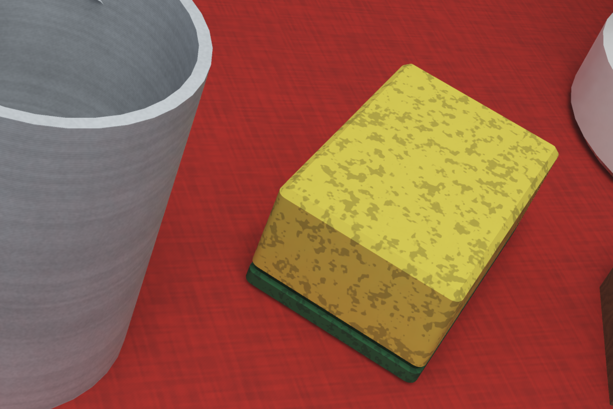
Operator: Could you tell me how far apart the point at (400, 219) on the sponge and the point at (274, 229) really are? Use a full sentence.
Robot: Going straight from the point at (400, 219) on the sponge to the point at (274, 229) covers 0.034m.
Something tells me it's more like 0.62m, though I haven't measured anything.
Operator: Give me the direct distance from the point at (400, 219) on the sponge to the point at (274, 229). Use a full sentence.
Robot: Between the point at (400, 219) on the sponge and the point at (274, 229), the distance is 0.034m.
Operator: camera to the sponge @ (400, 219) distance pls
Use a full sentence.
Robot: Along the camera's viewing axis, the sponge @ (400, 219) is 0.325m out.
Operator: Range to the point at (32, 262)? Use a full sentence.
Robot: Relative to the camera, the point at (32, 262) sits at a depth of 0.252m.
